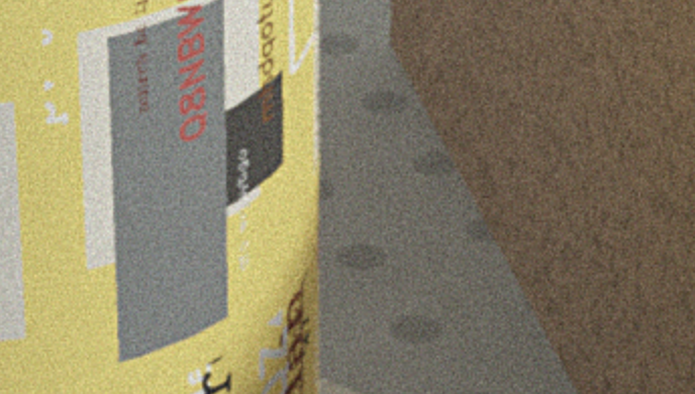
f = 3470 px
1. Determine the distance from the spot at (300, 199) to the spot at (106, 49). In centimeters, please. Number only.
4
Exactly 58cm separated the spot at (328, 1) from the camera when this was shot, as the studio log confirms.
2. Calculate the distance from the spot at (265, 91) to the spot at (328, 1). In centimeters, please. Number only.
23.5
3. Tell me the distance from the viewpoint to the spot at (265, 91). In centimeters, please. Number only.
34.6
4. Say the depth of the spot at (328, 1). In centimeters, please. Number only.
58
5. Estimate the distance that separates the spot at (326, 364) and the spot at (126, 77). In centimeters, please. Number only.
16.1
